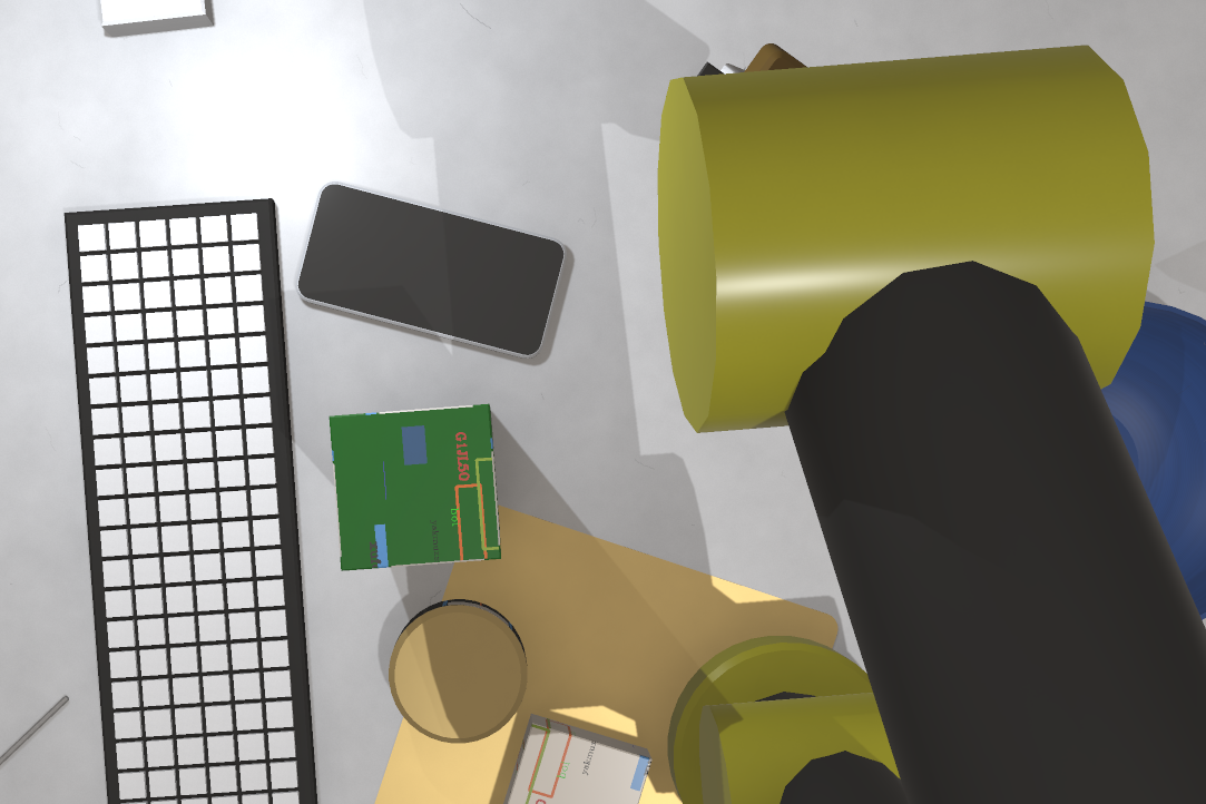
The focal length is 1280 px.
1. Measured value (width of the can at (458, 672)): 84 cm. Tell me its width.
About 84 millimeters, going by the photo. Is 84 cm a typo?
